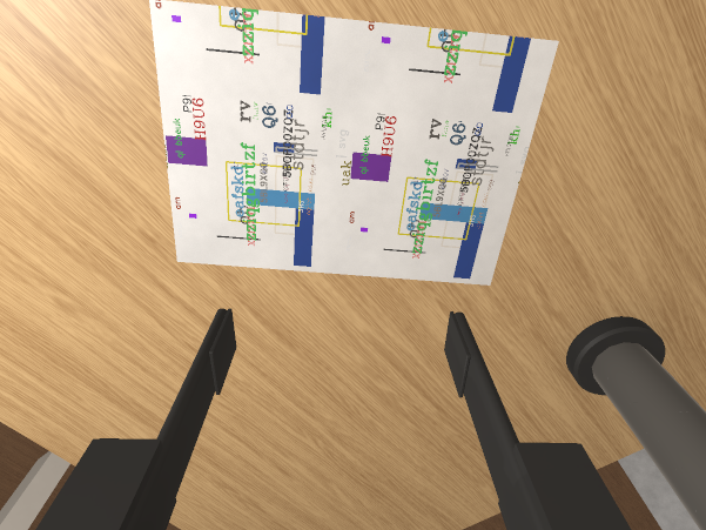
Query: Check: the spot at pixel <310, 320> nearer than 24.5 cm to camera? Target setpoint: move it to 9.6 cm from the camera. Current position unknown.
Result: No.
